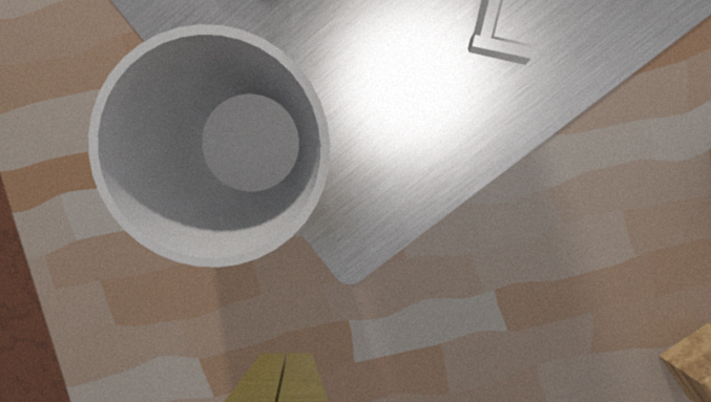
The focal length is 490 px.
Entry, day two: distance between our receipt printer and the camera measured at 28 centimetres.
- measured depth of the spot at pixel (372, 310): 25.6 centimetres
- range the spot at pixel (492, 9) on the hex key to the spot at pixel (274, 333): 19.2 centimetres
